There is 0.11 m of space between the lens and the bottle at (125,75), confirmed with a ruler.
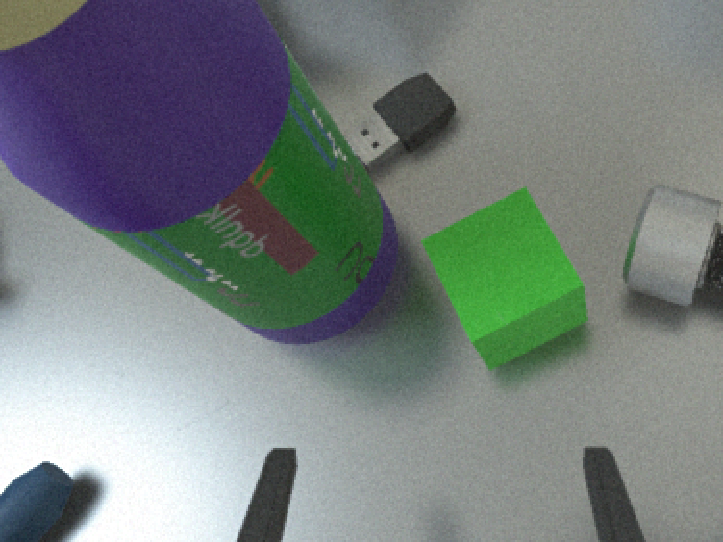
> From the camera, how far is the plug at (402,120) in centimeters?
20.5 cm.
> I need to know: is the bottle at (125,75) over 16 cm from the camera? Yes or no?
No.
